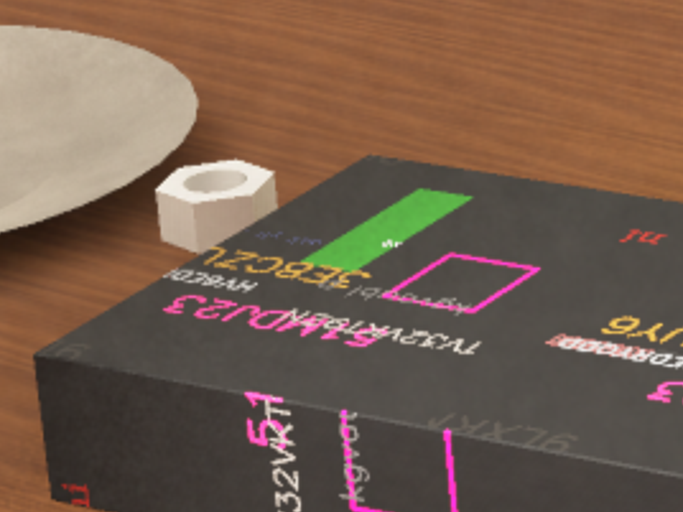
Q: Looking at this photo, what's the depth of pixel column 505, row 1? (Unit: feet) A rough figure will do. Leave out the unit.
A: 7
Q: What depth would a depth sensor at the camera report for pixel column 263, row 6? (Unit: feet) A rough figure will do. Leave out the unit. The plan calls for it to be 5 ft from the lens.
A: 7
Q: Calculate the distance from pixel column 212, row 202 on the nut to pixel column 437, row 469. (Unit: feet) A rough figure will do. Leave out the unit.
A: 1
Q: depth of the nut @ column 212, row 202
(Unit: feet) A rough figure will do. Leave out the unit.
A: 6
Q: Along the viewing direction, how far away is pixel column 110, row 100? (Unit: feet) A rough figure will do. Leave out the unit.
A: 7
